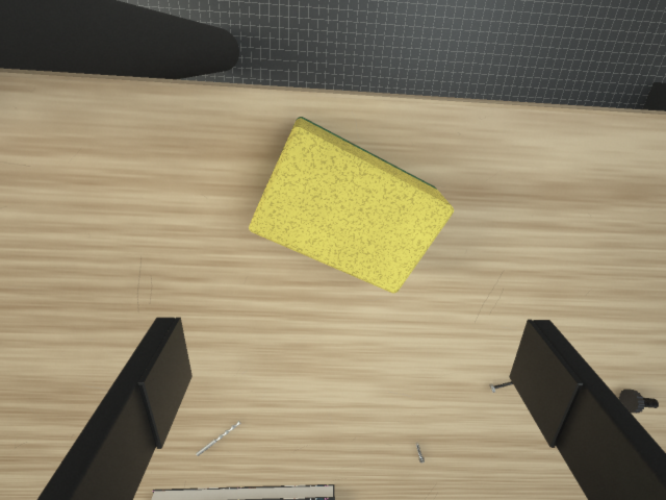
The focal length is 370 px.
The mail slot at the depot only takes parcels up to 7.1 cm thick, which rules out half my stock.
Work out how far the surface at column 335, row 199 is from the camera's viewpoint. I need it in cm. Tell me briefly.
20cm, roughly.

